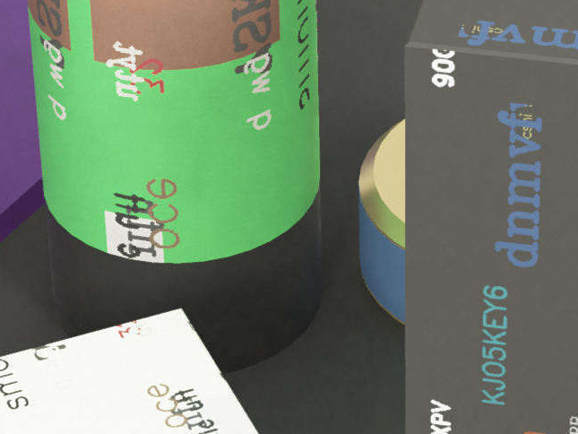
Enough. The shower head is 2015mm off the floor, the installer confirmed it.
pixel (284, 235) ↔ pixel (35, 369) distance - 105mm
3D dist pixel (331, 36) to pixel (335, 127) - 49mm
